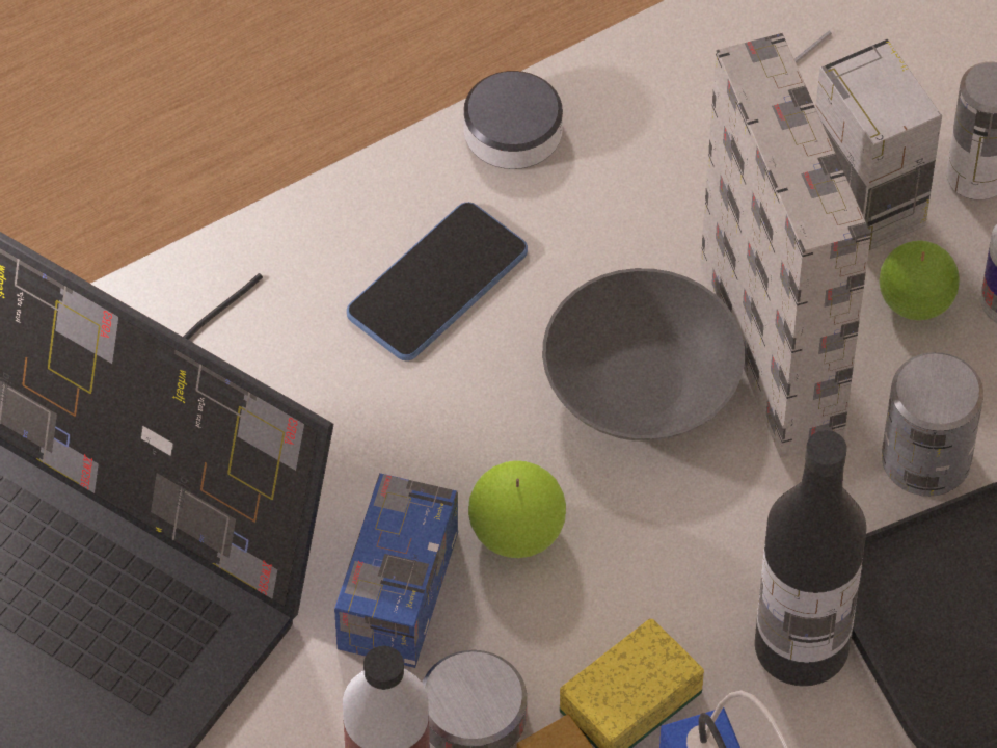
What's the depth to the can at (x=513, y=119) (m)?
I'd say 3.65 m.
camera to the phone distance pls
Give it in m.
Depth: 3.6 m.
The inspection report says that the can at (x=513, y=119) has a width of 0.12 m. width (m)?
0.12 m
